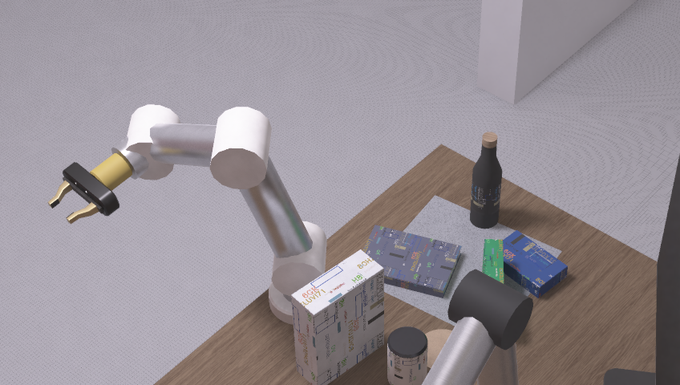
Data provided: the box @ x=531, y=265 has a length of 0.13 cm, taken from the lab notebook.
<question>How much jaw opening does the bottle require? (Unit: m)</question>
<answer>0.06 meters</answer>
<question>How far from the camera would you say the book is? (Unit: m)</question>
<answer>2.7 meters</answer>
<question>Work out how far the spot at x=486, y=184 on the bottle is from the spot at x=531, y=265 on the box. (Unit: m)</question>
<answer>0.18 meters</answer>
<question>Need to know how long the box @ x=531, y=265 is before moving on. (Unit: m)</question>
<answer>It looks closer to 0.13 meters, so I'd double-check that 0.13 cm.</answer>
